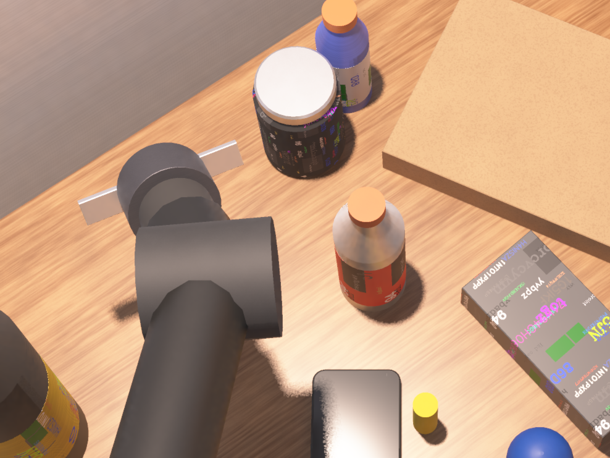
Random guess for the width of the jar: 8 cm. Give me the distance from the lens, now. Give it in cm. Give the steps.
True size ~ 7.3 cm
Opposite edges: (258, 120), (341, 102)
Apparent size = sqrt((341 - 258)**2 + (120 - 102)**2) = 85 px
Focal length ~ 1540 px
Depth = focal length * true size / apparent size = 1540 * 7.3 / 85 = 132.3 cm
